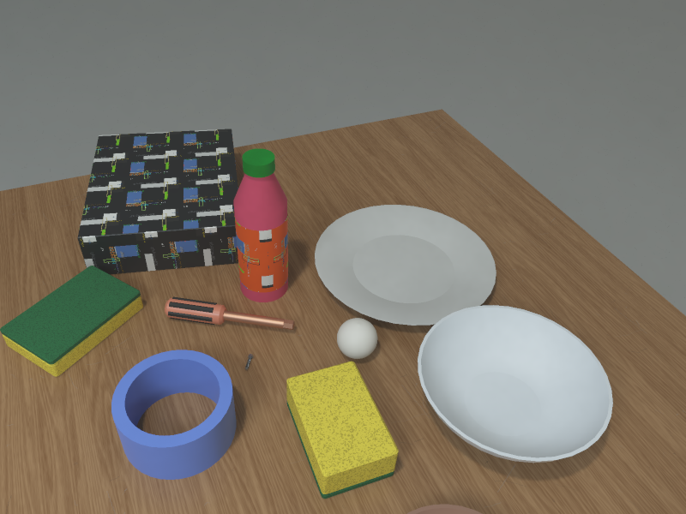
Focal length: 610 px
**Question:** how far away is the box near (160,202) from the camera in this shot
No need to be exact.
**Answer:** 68 centimetres

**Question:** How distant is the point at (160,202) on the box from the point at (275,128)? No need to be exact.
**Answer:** 207 centimetres

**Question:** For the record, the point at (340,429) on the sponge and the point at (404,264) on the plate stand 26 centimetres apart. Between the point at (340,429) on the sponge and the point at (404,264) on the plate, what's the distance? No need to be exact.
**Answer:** 26 centimetres

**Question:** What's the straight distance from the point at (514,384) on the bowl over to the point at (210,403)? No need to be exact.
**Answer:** 29 centimetres

